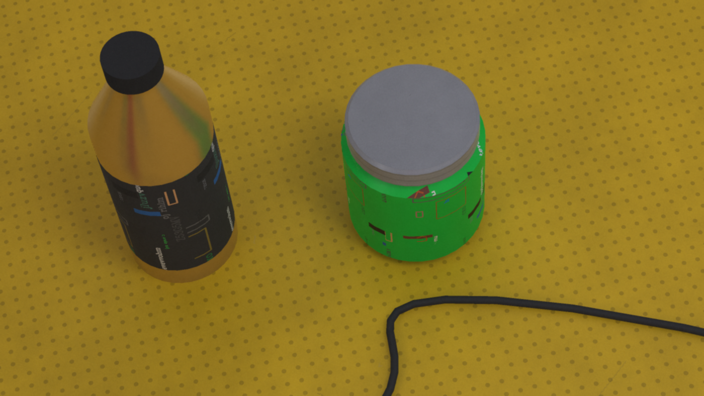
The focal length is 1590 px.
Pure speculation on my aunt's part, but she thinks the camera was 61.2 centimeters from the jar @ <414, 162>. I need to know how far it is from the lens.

83.7 centimeters.

